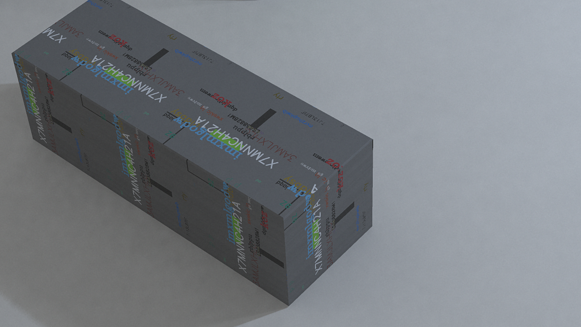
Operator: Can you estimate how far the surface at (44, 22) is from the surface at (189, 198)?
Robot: Roughly 9.3in.
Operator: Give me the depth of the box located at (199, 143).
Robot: Roughly 27.7in.
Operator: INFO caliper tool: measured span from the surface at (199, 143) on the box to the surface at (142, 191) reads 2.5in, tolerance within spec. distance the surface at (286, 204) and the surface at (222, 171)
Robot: Roughly 1.6in.
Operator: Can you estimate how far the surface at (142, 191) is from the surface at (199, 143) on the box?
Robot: 2.5in.
